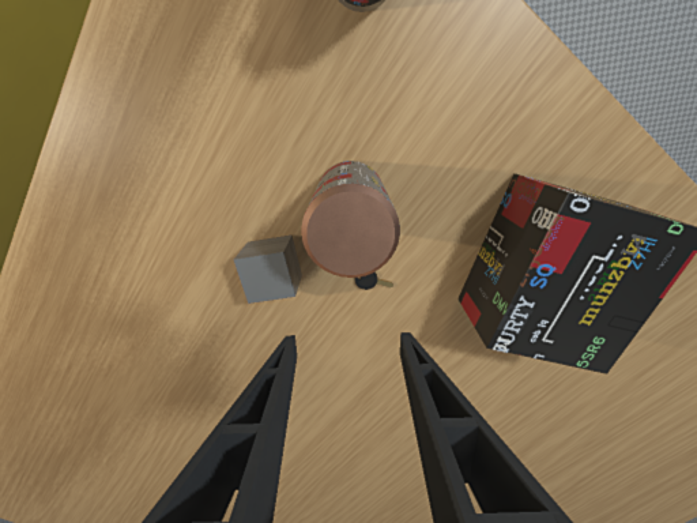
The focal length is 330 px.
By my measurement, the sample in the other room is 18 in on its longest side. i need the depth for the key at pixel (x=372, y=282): ~14.3 in
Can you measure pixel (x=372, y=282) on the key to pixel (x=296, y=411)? ~8.8 in
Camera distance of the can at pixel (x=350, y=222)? ~8.4 in
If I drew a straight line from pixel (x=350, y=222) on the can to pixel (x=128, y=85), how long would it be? ~9.7 in
